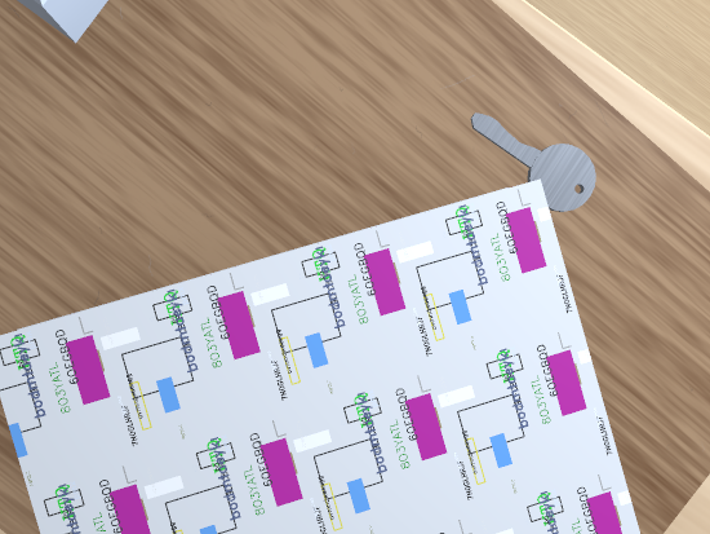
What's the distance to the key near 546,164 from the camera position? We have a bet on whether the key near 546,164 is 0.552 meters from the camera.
0.288 meters.
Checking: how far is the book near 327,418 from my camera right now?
About 0.247 meters.
